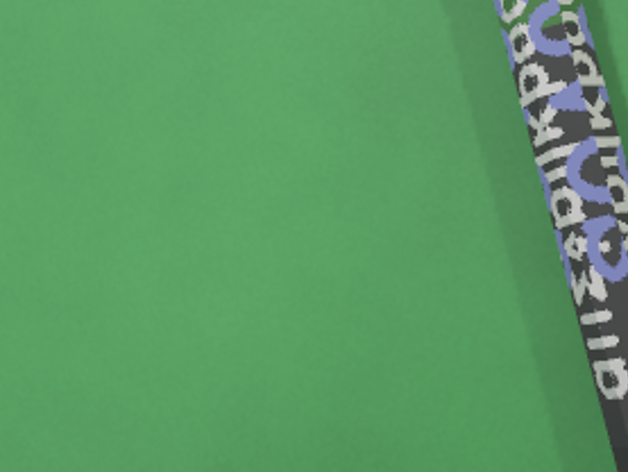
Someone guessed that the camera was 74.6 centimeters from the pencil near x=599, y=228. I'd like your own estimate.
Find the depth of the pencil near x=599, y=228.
Approximately 13.6 centimeters.
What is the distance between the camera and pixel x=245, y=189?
Approximately 15.9 centimeters.
